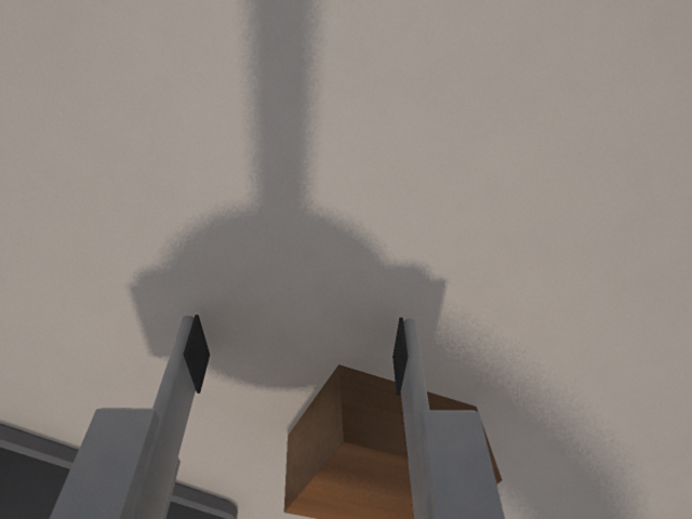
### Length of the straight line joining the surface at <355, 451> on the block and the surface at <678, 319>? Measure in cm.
12.3 cm.

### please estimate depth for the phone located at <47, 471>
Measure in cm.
17.7 cm.

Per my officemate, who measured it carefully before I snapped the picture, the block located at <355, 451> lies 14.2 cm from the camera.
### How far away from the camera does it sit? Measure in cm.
14.2 cm.

